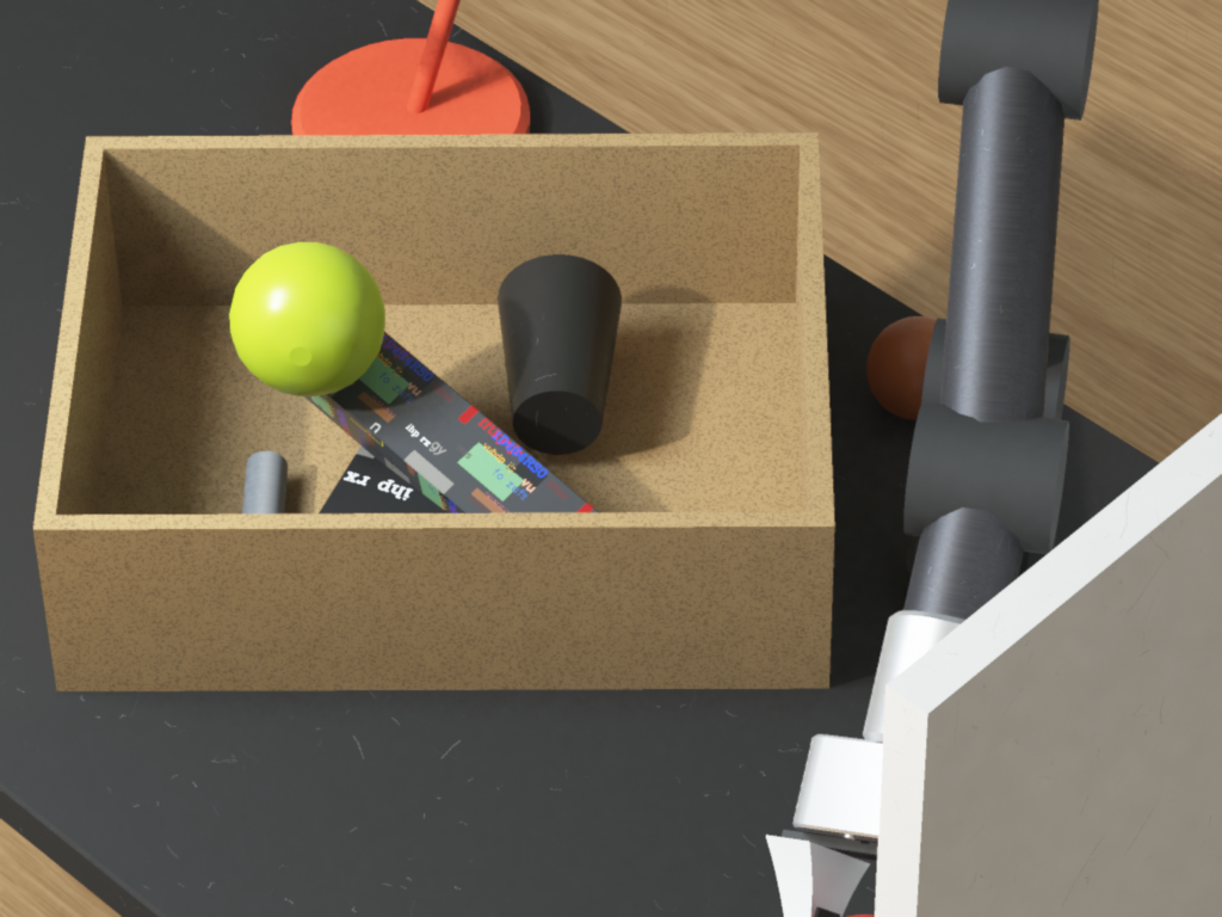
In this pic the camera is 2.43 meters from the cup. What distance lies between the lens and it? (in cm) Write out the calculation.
Distance = 243.0 cm (given)
So the depth is 243.0 cm.
